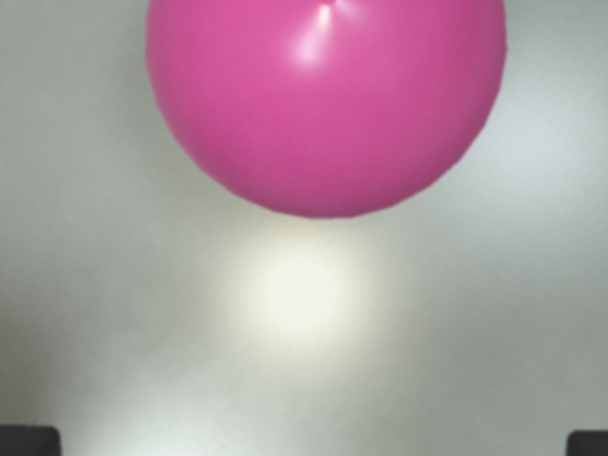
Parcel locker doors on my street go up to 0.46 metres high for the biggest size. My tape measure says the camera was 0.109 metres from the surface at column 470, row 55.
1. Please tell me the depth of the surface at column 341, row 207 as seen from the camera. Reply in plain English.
0.118 metres from the camera.
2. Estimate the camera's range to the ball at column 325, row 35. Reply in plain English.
0.102 metres.
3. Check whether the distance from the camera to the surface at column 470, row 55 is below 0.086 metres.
No
